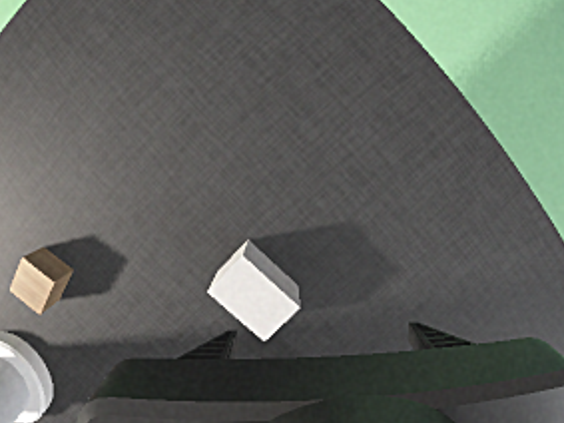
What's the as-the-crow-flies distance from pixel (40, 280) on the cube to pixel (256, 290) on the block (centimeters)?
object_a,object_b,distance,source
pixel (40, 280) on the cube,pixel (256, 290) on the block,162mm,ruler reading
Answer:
16.2 cm
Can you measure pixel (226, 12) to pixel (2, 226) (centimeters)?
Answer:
24.5 cm
